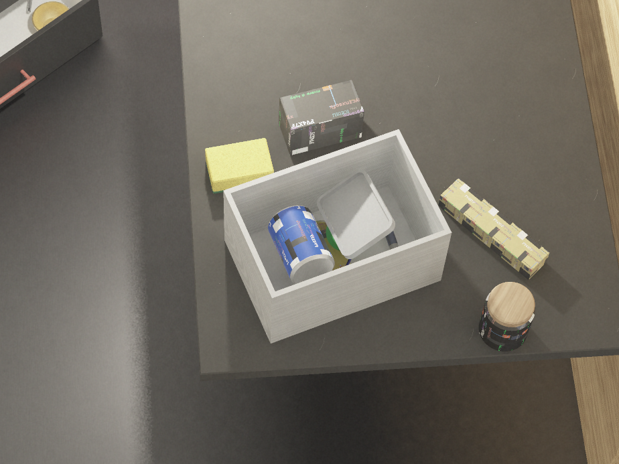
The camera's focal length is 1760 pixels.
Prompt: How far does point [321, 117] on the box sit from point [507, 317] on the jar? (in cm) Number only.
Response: 47

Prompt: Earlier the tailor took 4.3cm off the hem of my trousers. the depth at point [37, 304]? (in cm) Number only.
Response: 361

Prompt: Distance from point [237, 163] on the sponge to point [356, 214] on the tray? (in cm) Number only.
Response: 25

